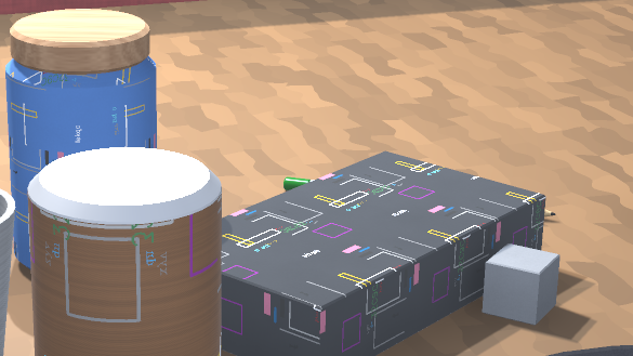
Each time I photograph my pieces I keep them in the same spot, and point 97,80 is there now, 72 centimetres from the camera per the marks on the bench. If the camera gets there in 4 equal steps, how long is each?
18 centimetres
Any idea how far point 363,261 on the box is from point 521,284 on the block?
approximately 7.7 centimetres
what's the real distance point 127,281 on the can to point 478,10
approximately 79 centimetres
